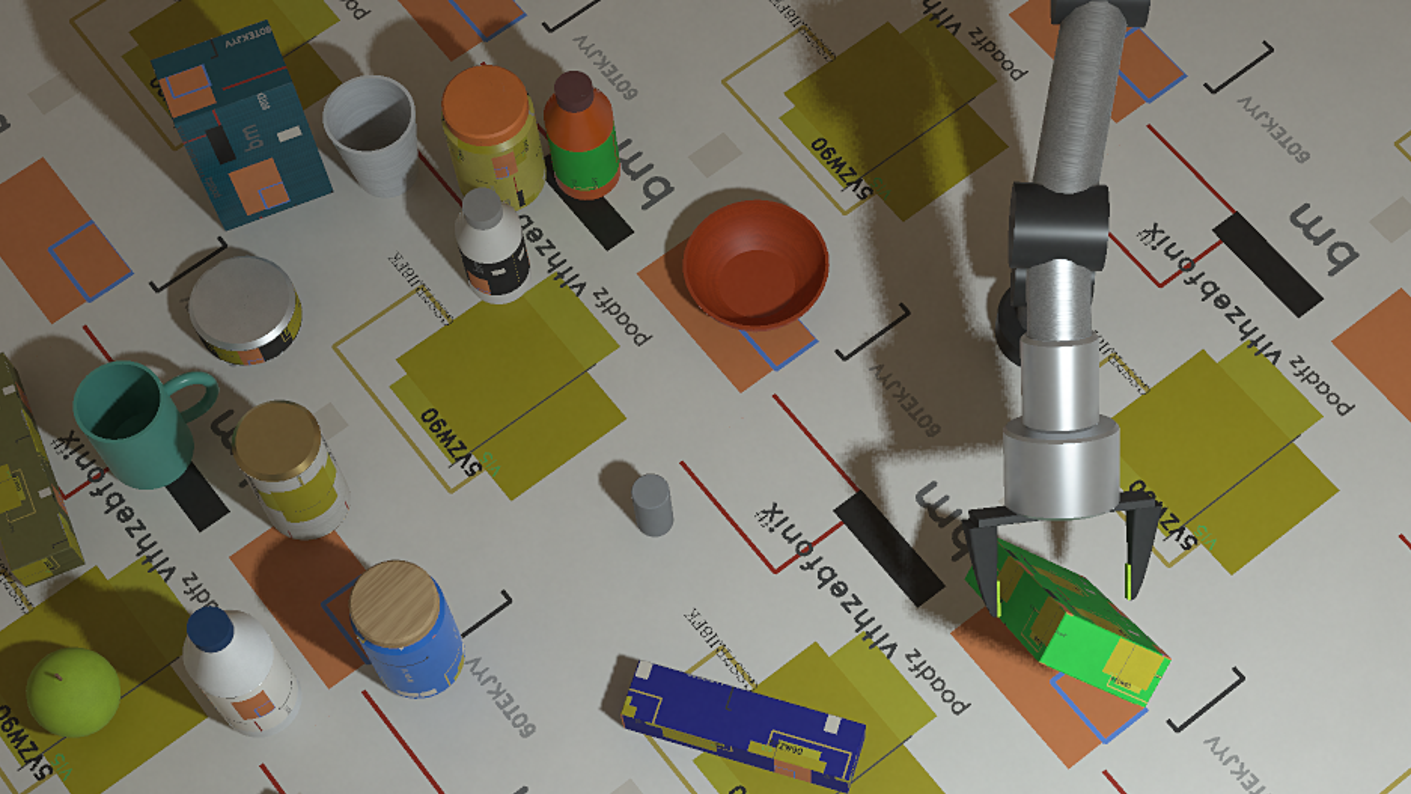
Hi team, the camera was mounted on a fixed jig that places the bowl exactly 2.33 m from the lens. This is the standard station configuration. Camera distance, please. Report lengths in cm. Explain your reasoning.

Distance from the camera ≈ 233.0 cm, as given
Answer: 233.0 cm
